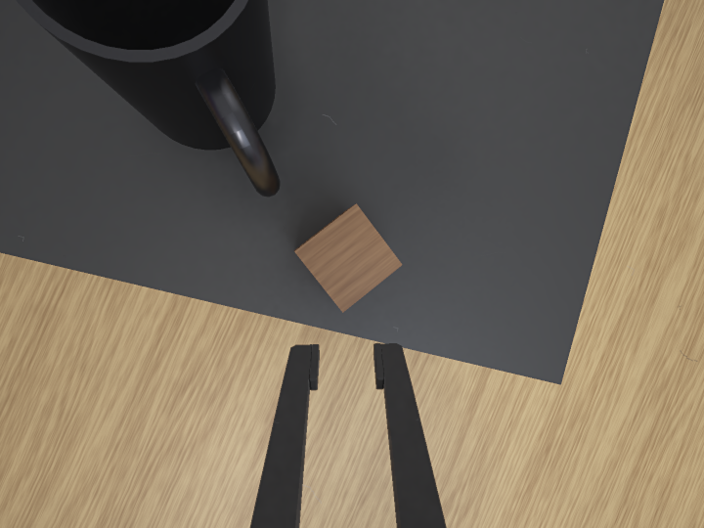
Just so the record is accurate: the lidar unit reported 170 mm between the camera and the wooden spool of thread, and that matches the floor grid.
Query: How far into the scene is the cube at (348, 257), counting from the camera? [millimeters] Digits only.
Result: 179
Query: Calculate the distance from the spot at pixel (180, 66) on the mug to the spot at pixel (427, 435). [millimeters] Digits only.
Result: 209
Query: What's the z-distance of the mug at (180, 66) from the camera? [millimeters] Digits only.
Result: 111
